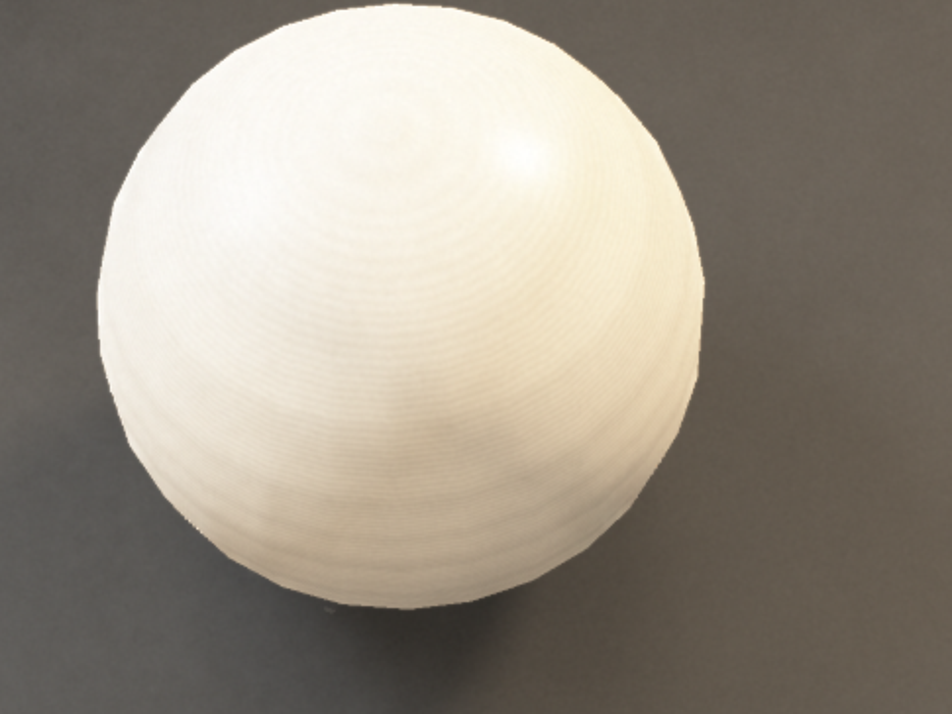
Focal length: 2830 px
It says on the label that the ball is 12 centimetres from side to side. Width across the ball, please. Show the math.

Actual span ≈ 12.0 cm (your figure)
No estimate is needed, so the answer is 12.0 cm.
